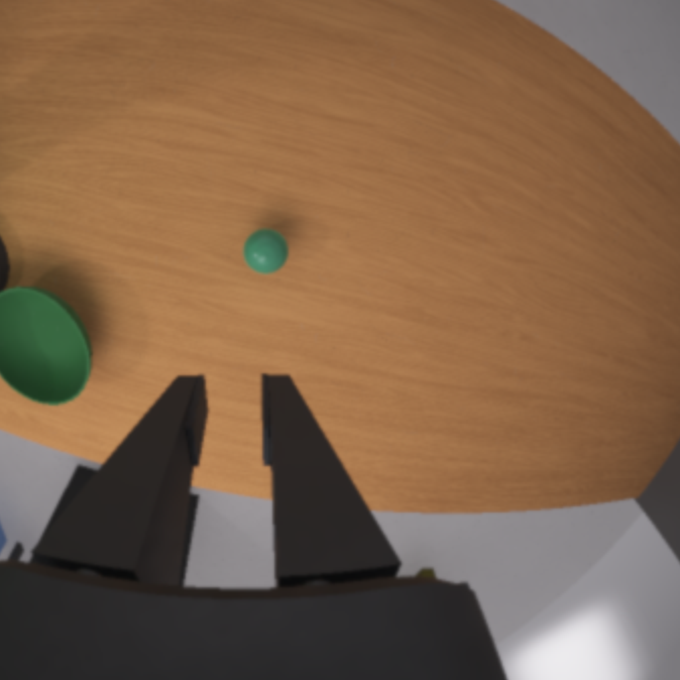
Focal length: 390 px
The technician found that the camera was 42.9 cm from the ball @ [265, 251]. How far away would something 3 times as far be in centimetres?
128.7

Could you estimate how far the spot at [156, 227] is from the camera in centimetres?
44.1

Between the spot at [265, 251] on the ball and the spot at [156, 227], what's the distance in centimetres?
15.4

